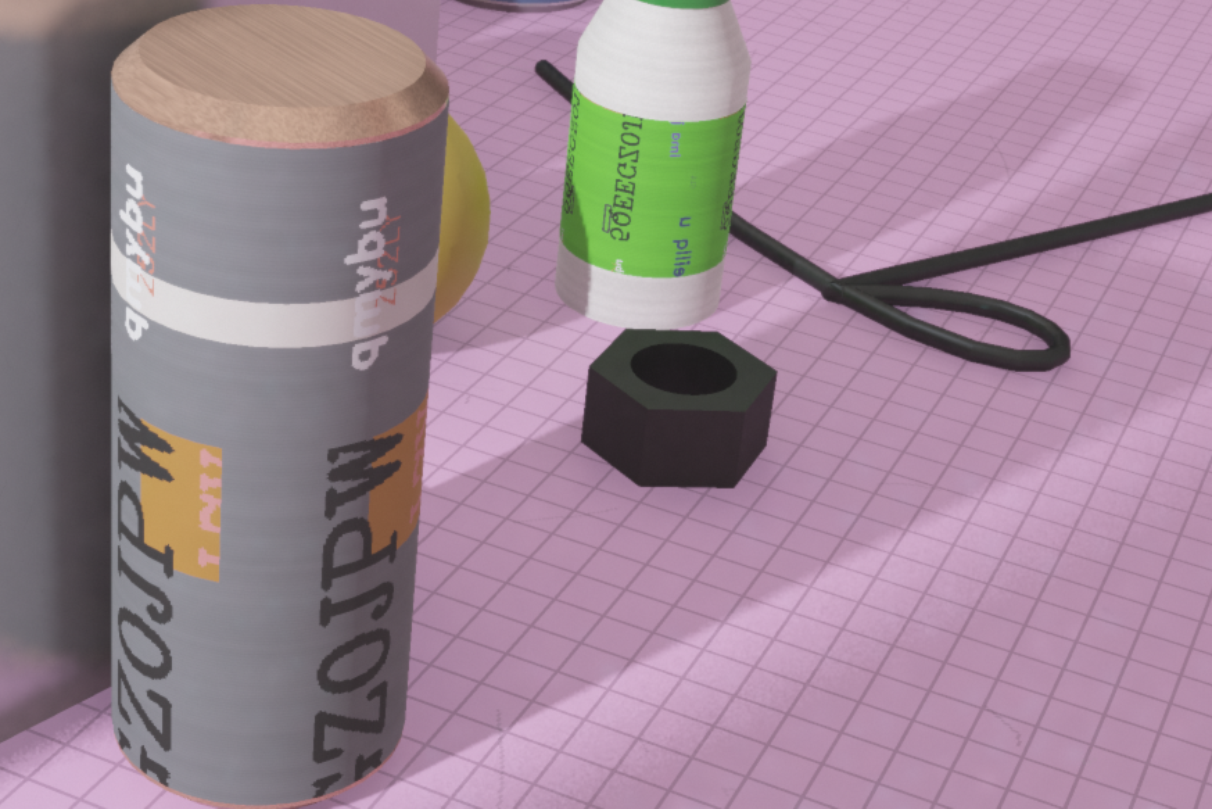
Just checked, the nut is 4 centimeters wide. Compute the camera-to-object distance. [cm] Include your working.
Physical span = 4.0 cm, as given
Endpoints: (583, 405), (772, 411)
Apparent span = sqrt((772 - 583)^2 + (411 - 405)^2) = 189 px
Focal length: about 2250 px
Distance = focal length * physical span / apparent span = 2250 * 4.0 / 189 = 47.6 cm
